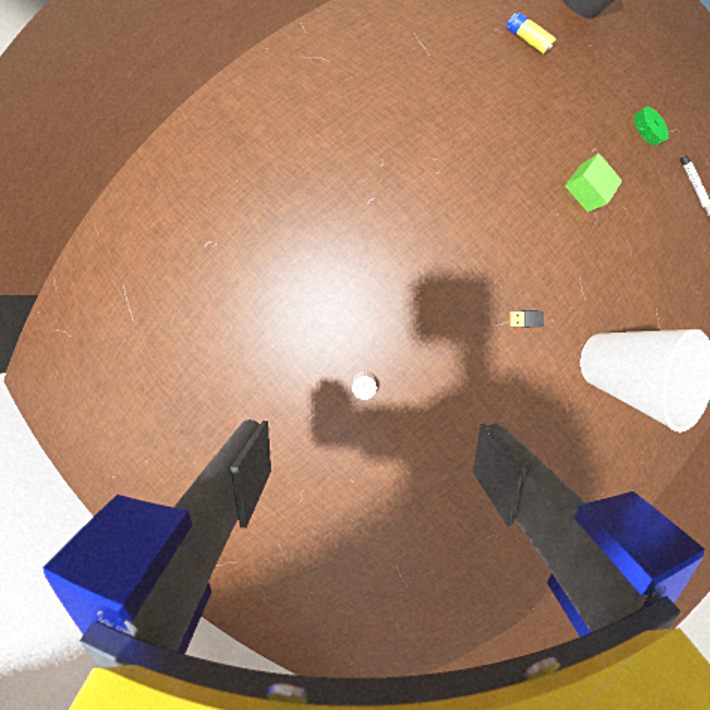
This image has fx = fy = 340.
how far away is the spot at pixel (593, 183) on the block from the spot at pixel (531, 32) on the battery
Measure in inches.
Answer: 7.4 inches.
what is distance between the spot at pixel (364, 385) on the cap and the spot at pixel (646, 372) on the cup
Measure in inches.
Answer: 7.9 inches.
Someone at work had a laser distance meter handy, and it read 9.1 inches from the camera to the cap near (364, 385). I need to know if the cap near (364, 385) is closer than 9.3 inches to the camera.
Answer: Yes.
